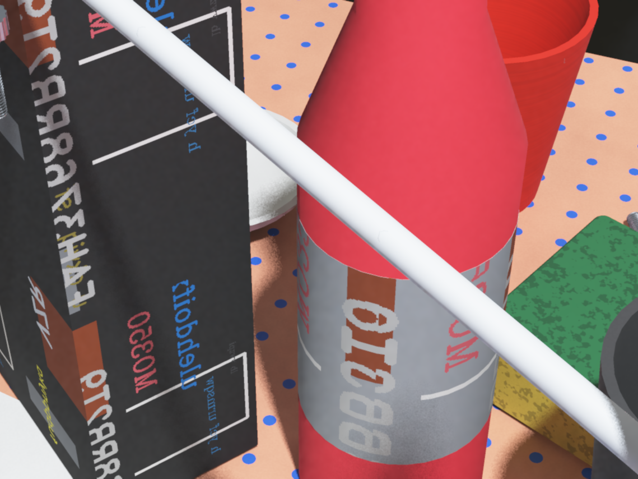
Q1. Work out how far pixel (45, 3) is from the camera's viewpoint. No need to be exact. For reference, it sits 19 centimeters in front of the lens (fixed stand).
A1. 19 centimeters

